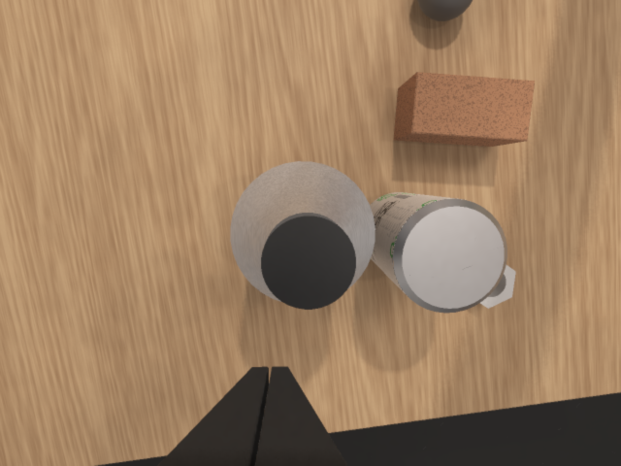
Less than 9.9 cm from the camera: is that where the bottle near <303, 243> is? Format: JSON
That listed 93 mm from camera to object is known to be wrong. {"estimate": false}
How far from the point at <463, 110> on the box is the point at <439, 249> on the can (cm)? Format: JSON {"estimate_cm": 11.9}
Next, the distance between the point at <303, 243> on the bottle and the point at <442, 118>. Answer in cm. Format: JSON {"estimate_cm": 20.1}
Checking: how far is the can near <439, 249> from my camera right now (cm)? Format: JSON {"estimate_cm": 21.7}
